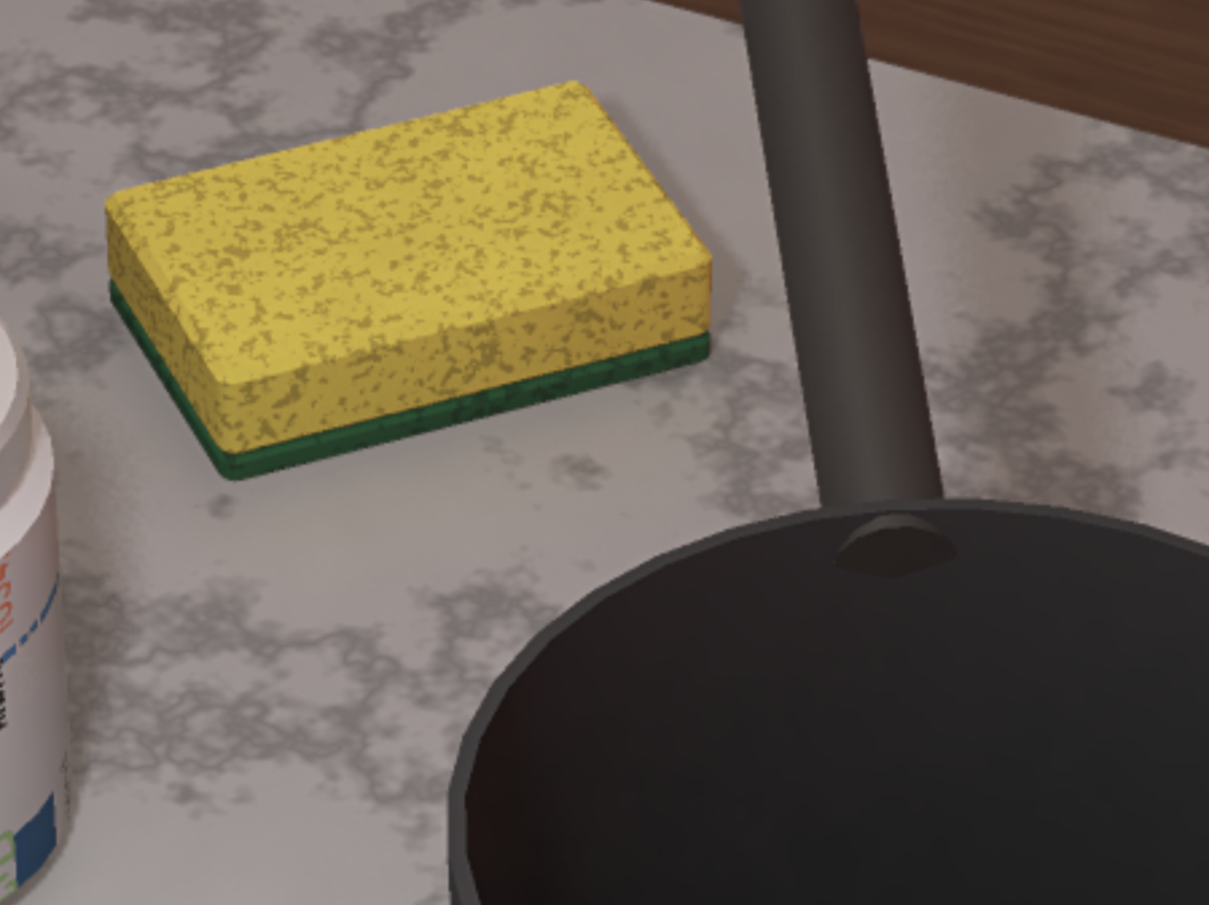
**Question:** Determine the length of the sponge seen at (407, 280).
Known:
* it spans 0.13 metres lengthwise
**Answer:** 0.13 metres

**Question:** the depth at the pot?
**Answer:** 1.54 metres

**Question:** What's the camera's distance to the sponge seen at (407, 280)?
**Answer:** 1.68 metres

